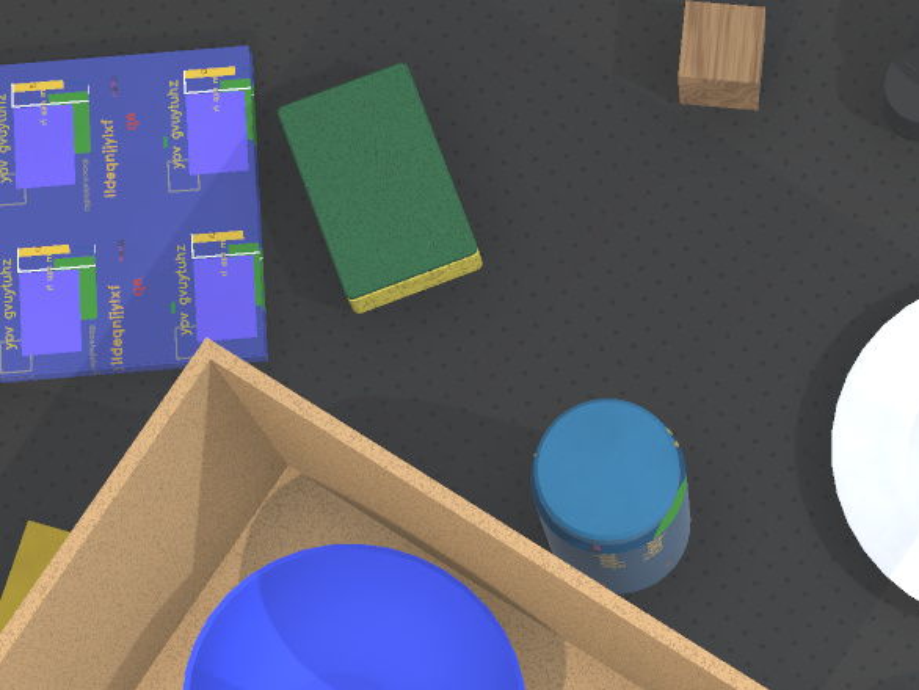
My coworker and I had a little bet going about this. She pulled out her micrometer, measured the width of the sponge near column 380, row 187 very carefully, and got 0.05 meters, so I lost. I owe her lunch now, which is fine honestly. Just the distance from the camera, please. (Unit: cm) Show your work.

True size = 5.0 cm (given)
Edges: (316, 211), (445, 163)
Size in the image = √((445 - 316)² + (211 - 163)²) = 138 px
Focal length ≈ 2820 px
Distance from the camera = focal length · true size / size in the image = 2820 · 5.0 / 138 = 102.2 cm
